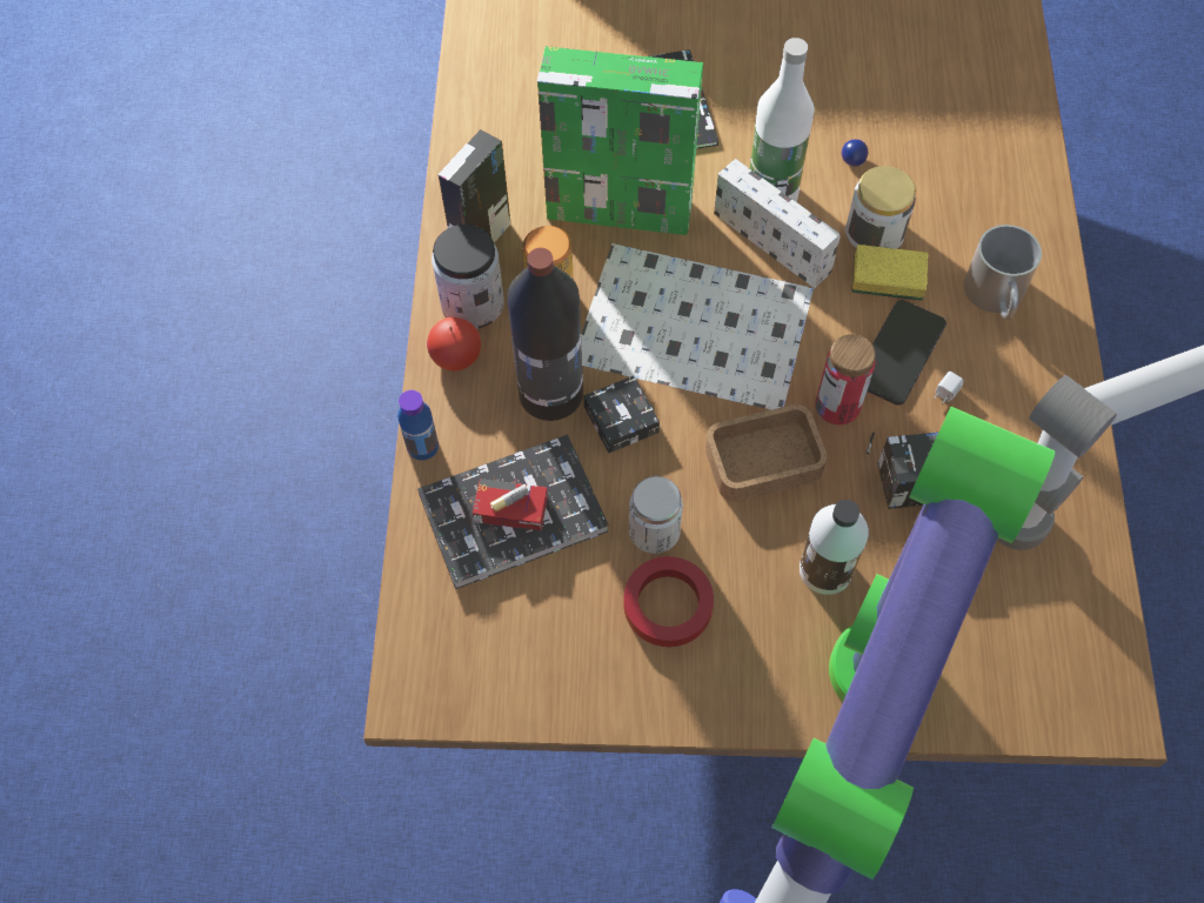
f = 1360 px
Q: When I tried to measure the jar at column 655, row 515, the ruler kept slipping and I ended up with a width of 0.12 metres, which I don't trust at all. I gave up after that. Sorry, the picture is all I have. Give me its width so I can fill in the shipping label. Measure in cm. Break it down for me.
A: Distance from the camera ≈ 167.5 cm
Endpoints: (629, 514), (681, 514)
Apparent span = 681 - 629 = 52 px
Actual span = distance from the camera * apparent span / focal length = 167.5 * 52 / 1360 = 6.4 cm
